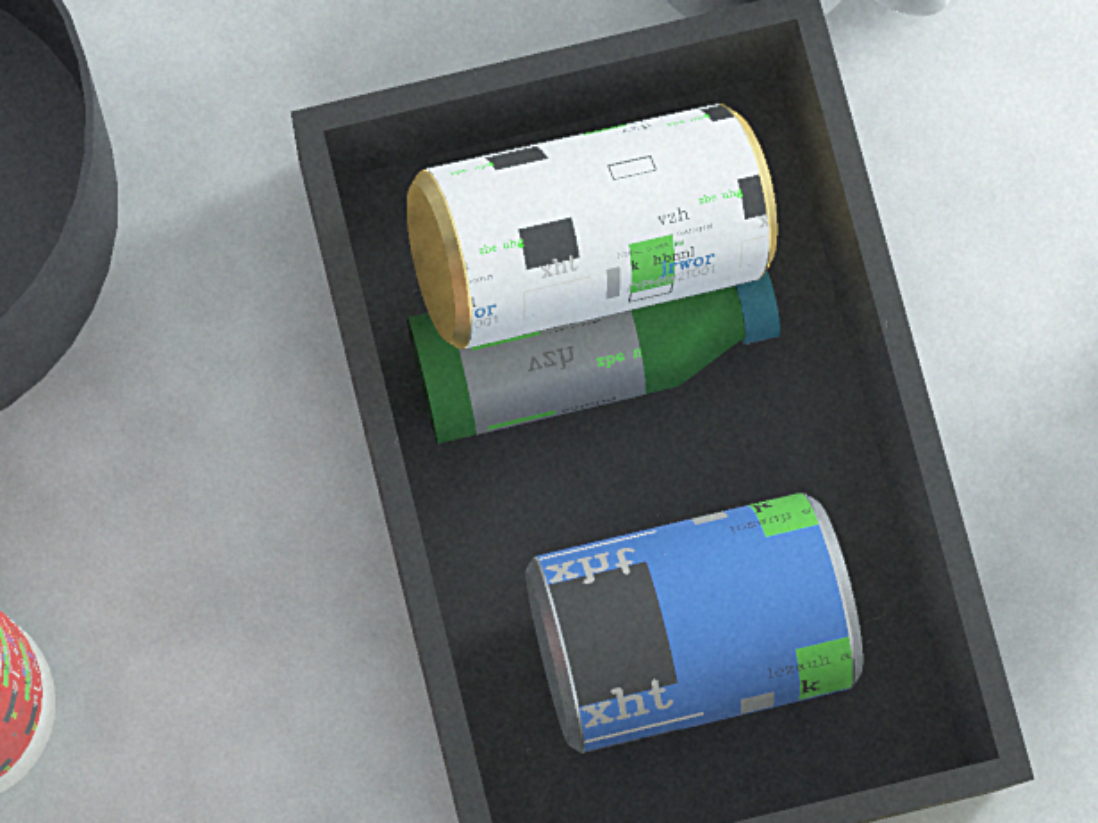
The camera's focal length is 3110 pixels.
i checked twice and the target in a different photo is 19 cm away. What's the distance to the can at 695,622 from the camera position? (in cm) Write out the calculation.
True size ~ 11.2 cm
Endpoints: (544, 658), (849, 584)
Size in pixels = sqrt((849 - 544)**2 + (658 - 584)**2) = 314 px
Distance = focal length * true size / size in pixels = 3110 * 11.2 / 314 = 110.9 cm
